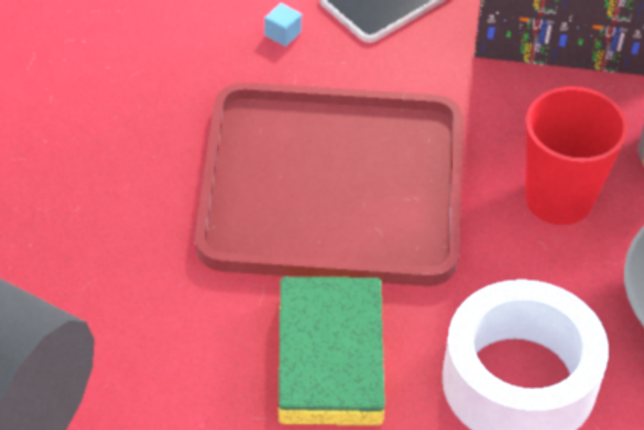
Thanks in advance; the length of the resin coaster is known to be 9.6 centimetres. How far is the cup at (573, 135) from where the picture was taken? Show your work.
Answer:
Actual span: about 10.1 cm
Edges: (576, 87), (576, 222)
Span in the image = 222 - 87 = 135 px
Focal length: about 1620 px
Depth = focal length * actual span / span in the image = 1620 * 10.1 / 135 = 121.2 cm
